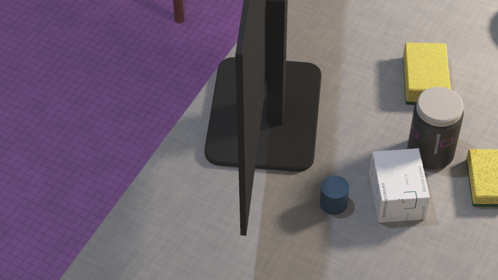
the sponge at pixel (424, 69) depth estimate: 1.74 meters.
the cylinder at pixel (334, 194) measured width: 0.04 meters.
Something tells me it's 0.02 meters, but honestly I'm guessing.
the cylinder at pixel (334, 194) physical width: 0.04 meters.
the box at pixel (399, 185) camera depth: 1.57 meters.
